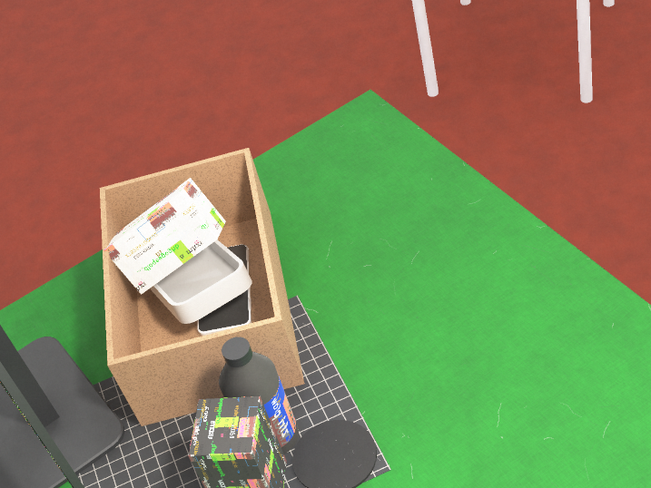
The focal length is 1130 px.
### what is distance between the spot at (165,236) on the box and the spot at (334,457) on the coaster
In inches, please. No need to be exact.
13 inches

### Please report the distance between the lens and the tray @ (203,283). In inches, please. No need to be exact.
56 inches

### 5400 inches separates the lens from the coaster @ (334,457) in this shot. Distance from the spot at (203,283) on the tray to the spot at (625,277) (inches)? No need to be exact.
48 inches

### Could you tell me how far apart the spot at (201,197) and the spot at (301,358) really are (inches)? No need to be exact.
9 inches

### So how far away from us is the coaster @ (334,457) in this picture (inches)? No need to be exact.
About 49 inches, going by the photo. Is 5400 inches a typo?

